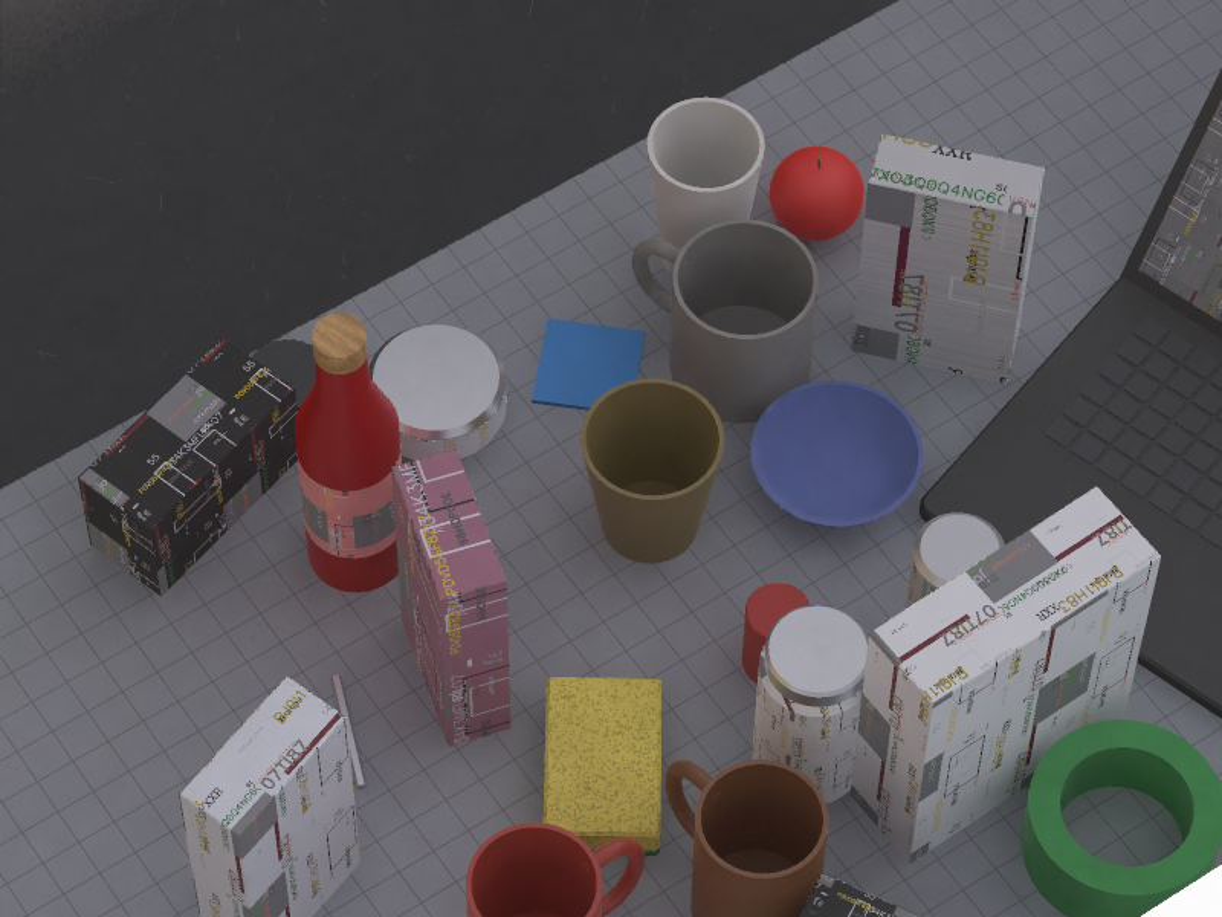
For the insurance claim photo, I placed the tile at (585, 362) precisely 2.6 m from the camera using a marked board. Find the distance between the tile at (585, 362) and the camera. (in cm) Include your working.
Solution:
Distance: about 260.0 cm (given)
Answer: 260.0 cm
